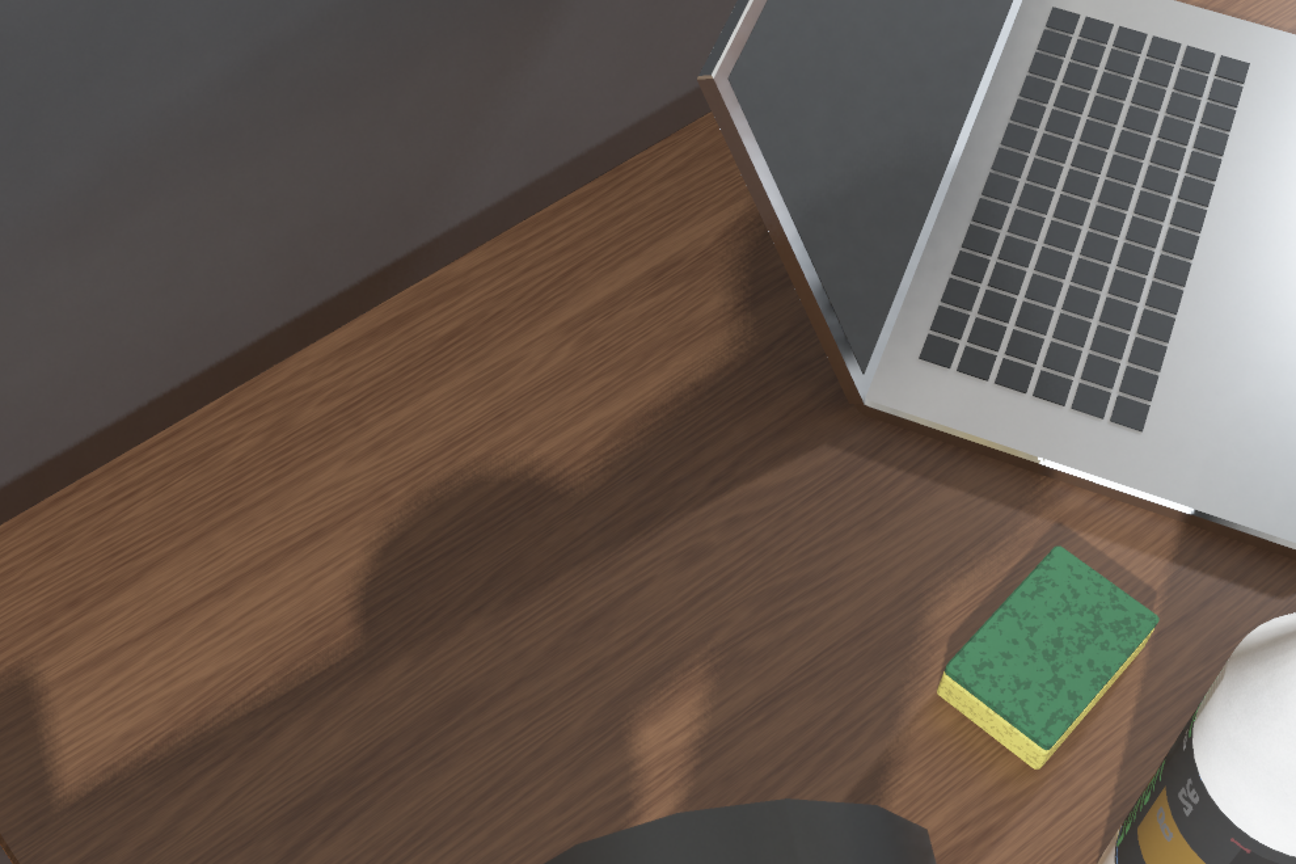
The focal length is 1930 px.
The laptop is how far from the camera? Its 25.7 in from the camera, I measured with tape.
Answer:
25.7 in.
